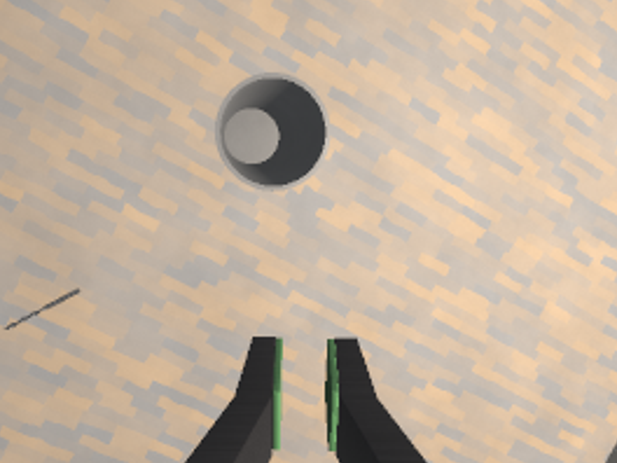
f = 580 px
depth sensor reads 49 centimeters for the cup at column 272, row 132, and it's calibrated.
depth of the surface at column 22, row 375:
48 centimeters
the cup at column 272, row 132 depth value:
49 centimeters
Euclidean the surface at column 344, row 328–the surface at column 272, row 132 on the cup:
19 centimeters
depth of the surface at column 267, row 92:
41 centimeters
